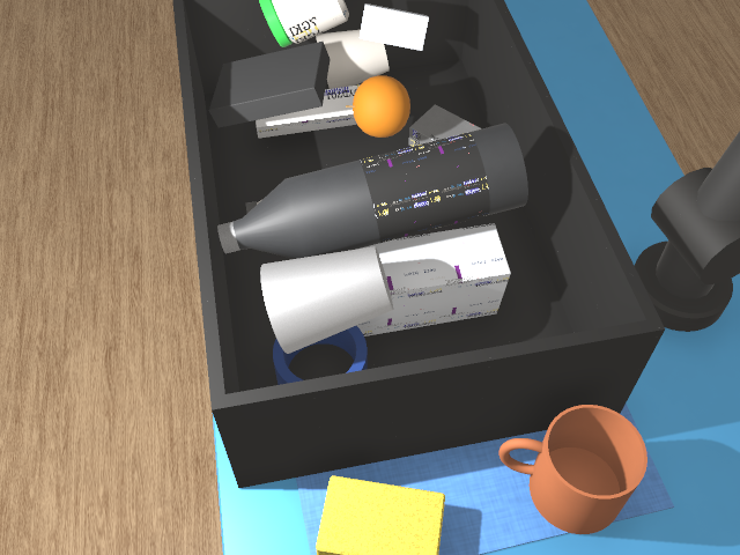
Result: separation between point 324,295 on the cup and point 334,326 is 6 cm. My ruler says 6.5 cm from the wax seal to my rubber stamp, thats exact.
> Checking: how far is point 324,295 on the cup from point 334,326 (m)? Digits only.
0.06
